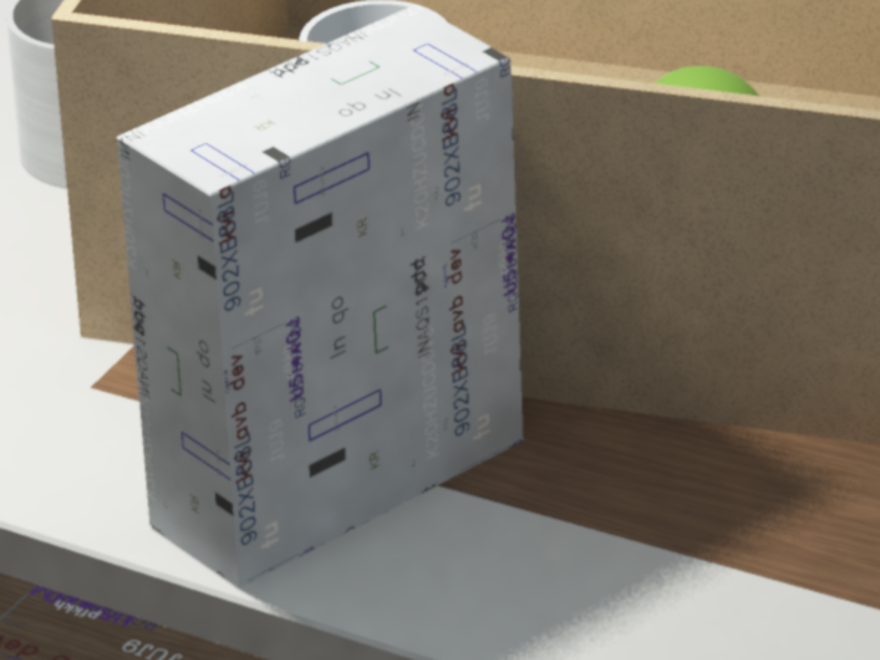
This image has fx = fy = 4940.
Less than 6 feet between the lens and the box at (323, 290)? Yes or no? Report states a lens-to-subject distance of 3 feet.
Yes
